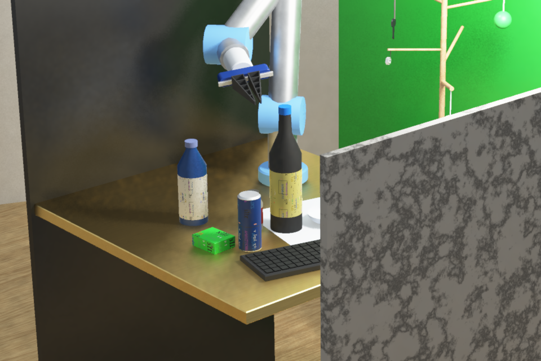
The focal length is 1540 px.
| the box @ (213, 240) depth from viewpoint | 3.5 m |
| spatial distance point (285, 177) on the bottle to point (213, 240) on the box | 0.22 m |
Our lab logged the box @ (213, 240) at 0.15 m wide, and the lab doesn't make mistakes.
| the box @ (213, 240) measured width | 0.15 m |
